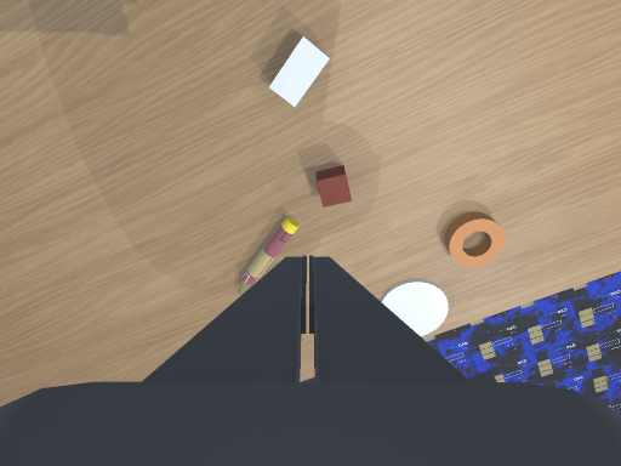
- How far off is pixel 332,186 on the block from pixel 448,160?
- 127mm
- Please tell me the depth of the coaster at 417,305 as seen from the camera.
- 510mm
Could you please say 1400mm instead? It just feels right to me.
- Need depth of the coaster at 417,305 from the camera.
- 510mm
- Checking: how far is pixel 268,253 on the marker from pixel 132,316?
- 207mm
